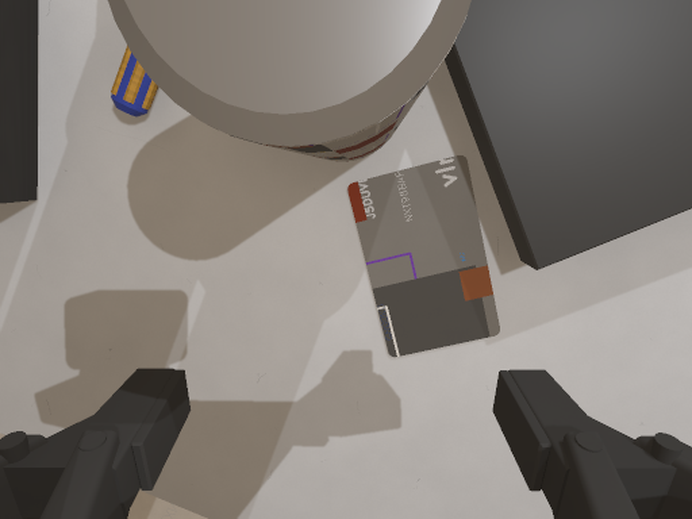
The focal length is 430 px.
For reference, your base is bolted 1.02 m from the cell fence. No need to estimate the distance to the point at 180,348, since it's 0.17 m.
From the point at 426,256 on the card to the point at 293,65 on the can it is 0.12 m.
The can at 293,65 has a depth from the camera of 0.05 m.
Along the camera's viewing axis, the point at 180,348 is 0.17 m out.
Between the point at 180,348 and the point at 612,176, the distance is 0.16 m.
